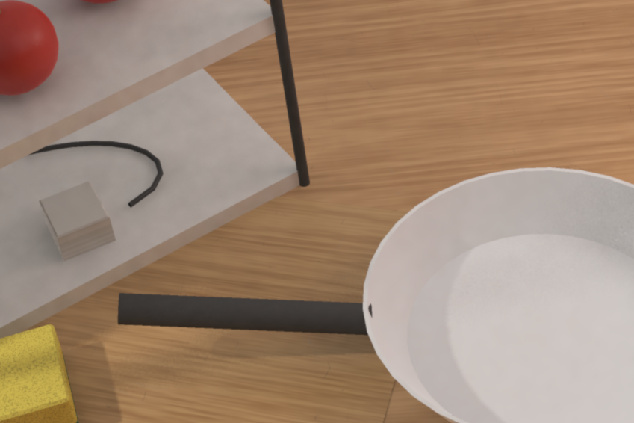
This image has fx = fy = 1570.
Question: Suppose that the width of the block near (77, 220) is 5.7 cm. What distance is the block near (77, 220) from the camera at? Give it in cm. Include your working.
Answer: Physical size ≈ 5.7 cm (your figure)
Edges: (50, 231), (104, 209)
Apparent size = √((104 - 50)² + (231 - 209)²) = 58 px
Depth = focal length · physical size / apparent size = 1570 · 5.7 / 58 = 154.3 cm
